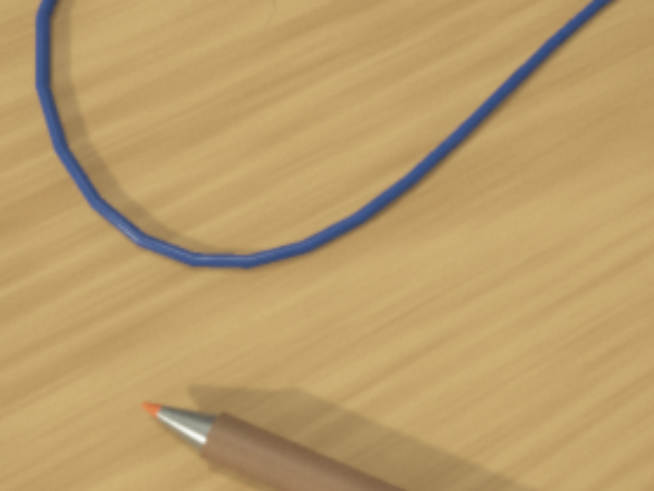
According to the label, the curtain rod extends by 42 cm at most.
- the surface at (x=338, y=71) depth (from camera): 22 cm
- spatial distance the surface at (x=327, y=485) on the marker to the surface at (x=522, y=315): 7 cm
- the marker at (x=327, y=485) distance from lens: 17 cm
